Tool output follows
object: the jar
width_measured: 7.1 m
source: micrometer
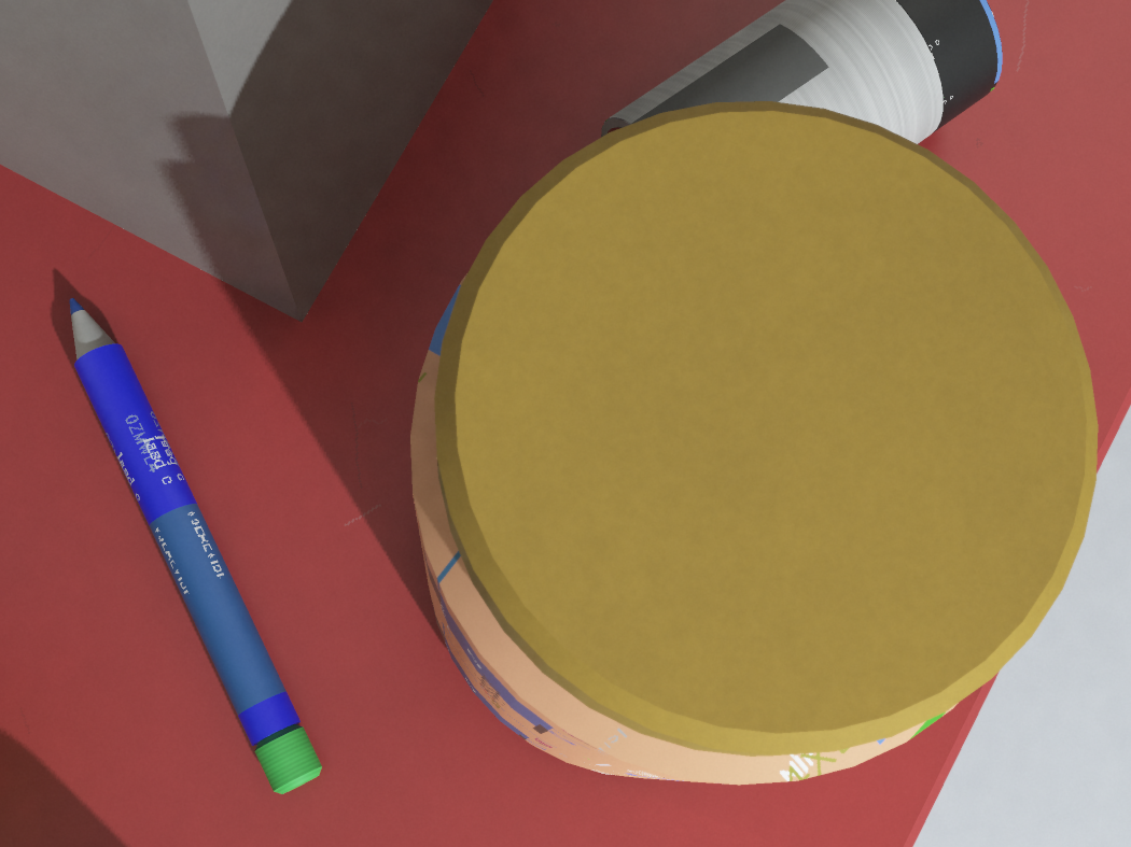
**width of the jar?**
I think there's been a mix-up: it looks like 7.1 centimeters, not 7.1 m.

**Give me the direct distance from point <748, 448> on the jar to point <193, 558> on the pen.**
About 12.4 centimeters.

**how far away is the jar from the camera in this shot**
About 14.6 centimeters.

